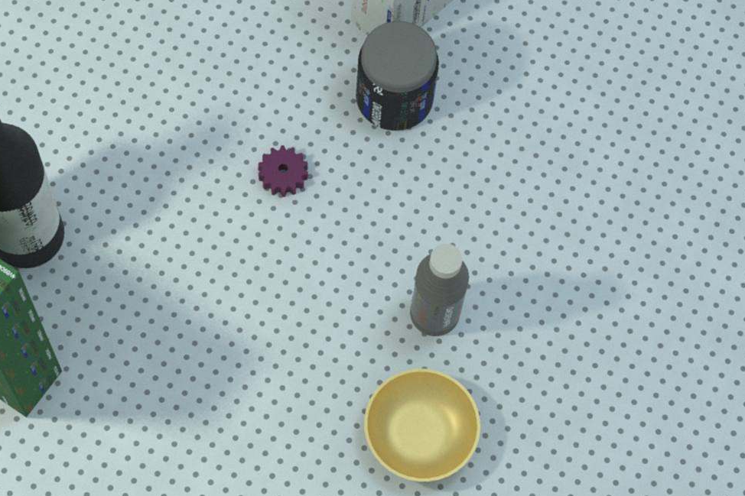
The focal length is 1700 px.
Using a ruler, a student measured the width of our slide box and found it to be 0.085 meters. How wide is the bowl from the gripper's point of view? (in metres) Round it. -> about 0.1 meters
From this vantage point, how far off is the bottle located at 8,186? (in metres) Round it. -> about 1.6 meters
